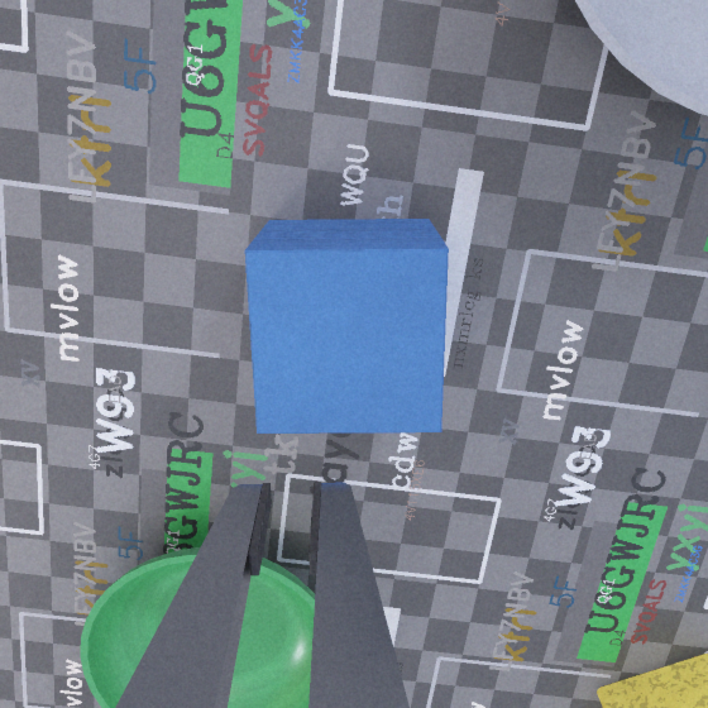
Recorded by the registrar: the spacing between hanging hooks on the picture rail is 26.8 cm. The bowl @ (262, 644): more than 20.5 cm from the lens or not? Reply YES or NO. YES
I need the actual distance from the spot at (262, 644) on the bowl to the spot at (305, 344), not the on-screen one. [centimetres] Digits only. 17.3
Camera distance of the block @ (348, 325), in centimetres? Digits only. 19.6
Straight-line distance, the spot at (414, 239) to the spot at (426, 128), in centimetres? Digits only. 5.3
